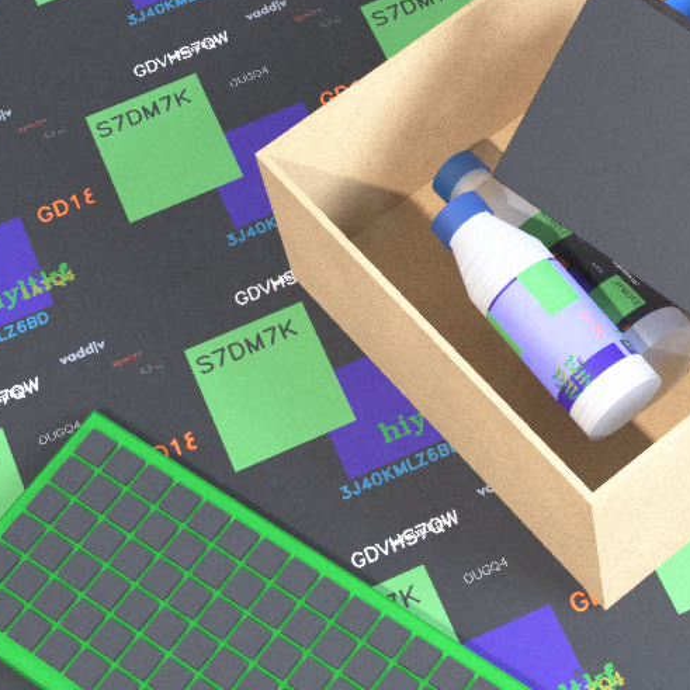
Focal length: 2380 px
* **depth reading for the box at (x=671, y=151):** 1145 mm
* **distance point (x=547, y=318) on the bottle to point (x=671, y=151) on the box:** 101 mm
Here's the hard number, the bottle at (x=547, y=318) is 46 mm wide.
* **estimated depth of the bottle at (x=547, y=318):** 1206 mm
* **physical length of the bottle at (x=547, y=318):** 146 mm
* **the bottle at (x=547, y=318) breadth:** 46 mm
